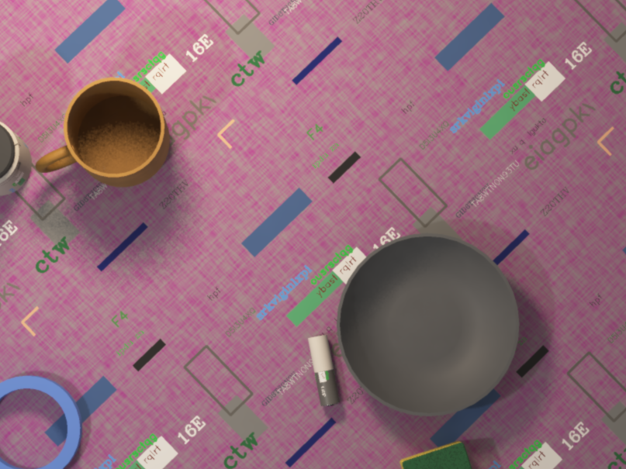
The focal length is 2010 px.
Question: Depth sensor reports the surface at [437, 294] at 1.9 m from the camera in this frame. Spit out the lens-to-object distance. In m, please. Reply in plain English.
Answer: It's 1.9 m, as stated.

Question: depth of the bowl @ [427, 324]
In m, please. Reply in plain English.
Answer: 1.9 m.

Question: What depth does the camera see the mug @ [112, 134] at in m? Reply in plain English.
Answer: 1.9 m.

